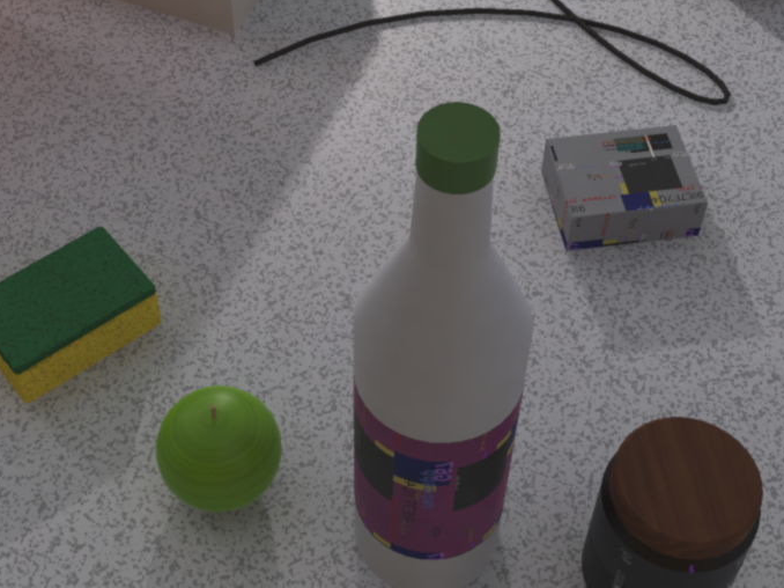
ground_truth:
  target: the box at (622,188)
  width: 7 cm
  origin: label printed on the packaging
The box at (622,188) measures 7 cm across.
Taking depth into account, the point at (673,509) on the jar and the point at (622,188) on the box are 20.4 cm apart.
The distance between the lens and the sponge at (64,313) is 59.3 cm.
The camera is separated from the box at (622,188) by 64.4 cm.
